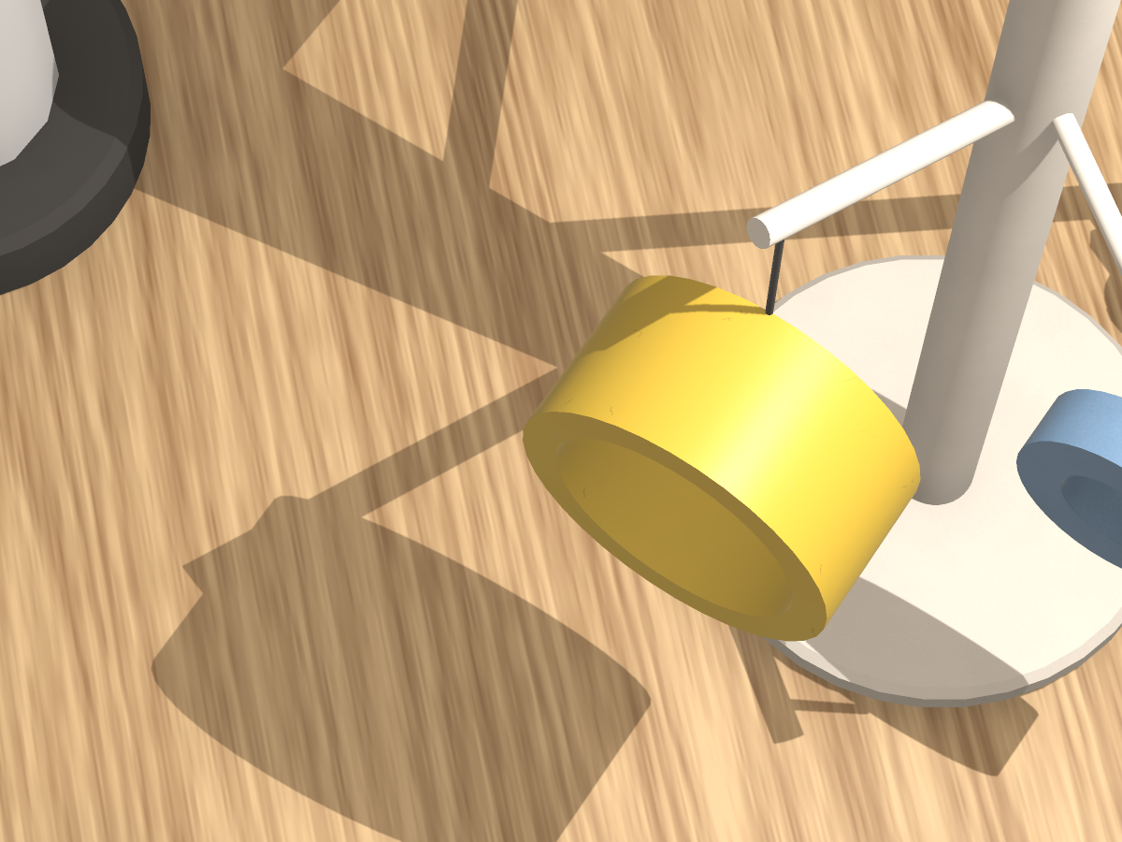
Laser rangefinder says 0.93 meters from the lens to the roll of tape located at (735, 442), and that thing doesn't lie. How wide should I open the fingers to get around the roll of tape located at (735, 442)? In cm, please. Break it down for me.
Distance from the camera = 93.0 cm (your figure)
Edge pixels: (578, 352), (870, 559)
Size in the image = sqrt((870 - 578)^2 + (559 - 352)^2) = 358 px
Focal length ≈ 3480 px
Actual size = distance from the camera * size in the image / focal length = 93.0 * 358 / 3480 = 9.6 cm
